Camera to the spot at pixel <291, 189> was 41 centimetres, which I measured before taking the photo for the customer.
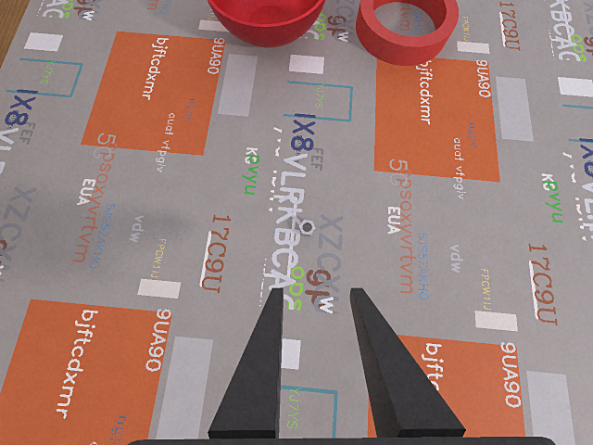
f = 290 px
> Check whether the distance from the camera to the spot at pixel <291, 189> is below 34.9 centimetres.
no
